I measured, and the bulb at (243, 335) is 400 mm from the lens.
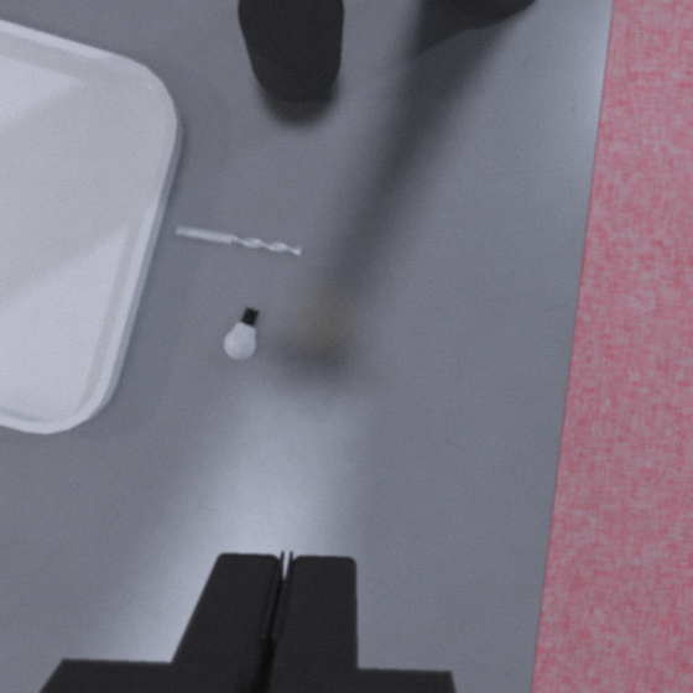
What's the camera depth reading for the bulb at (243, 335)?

The depth is 400 mm.

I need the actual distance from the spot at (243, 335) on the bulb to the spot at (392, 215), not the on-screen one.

It comes to 125 mm.

